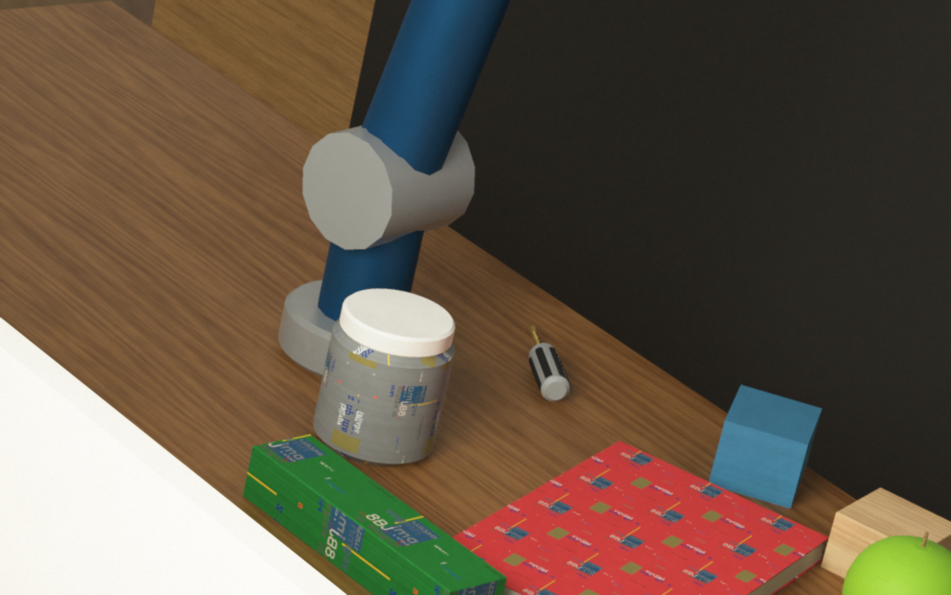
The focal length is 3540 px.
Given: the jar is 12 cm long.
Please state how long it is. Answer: 12 cm
